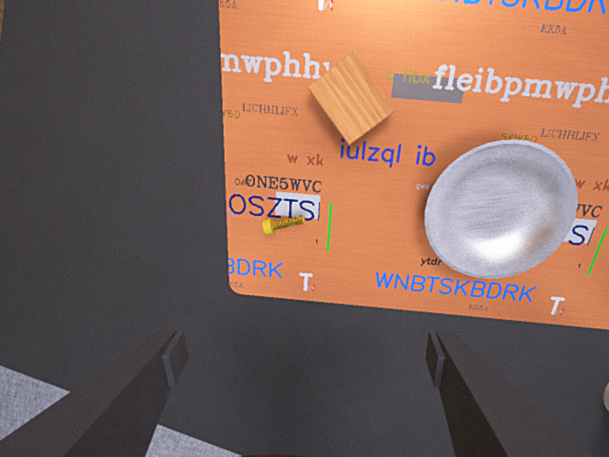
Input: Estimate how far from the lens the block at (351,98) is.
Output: About 281 mm.
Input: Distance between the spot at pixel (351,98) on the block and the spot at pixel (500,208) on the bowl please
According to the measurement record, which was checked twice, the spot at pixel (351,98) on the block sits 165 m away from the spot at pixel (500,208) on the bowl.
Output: Roughly 165 mm. The 165 m figure must have the wrong number or unit.
